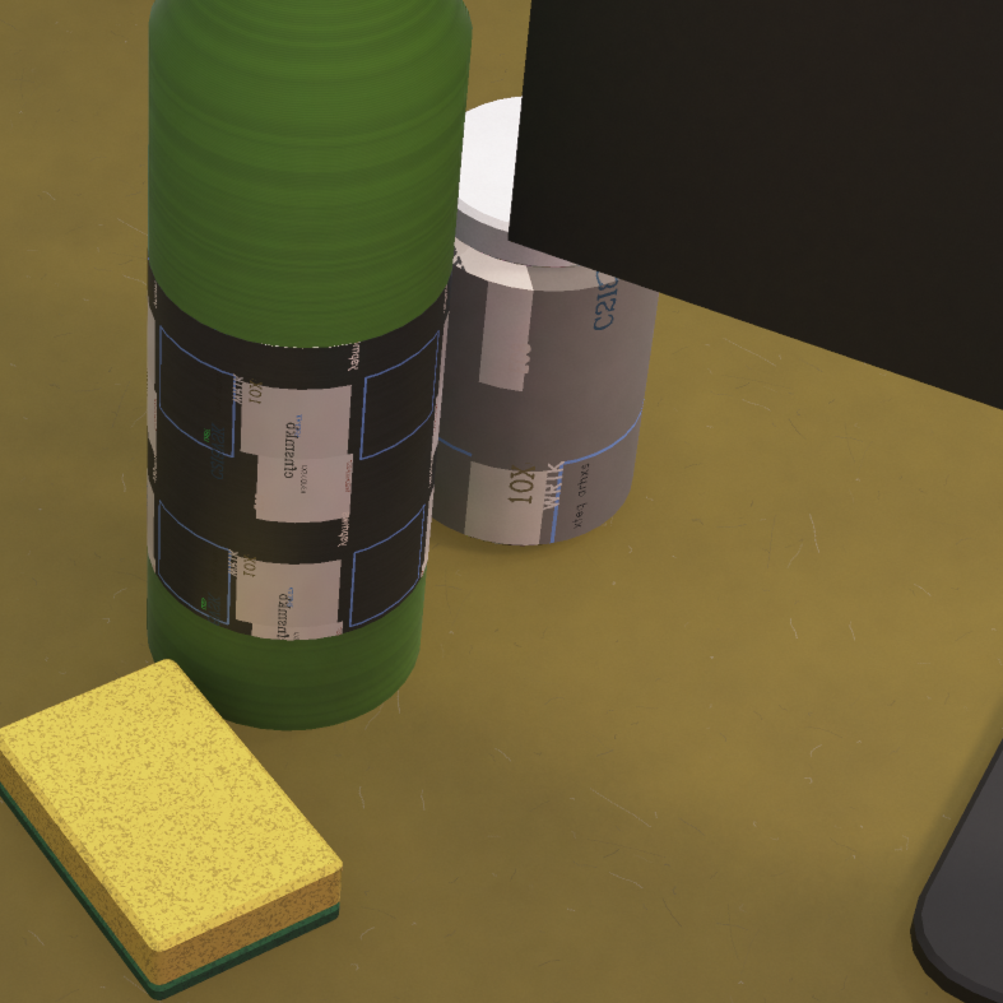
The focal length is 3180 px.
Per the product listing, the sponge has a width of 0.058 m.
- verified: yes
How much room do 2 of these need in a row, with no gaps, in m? 0.116
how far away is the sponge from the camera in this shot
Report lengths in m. 0.799
